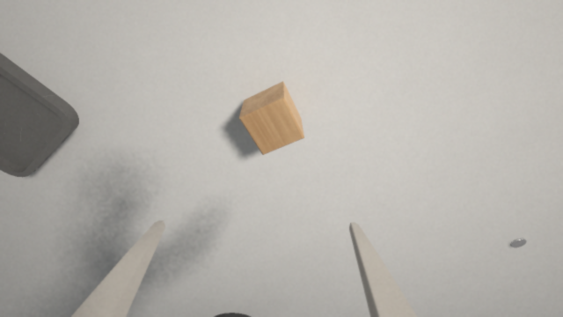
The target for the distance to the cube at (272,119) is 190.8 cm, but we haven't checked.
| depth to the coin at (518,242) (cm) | 33.9 |
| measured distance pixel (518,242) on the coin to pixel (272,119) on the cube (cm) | 38.3 |
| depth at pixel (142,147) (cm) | 24.7 |
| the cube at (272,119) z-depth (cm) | 18.9 |
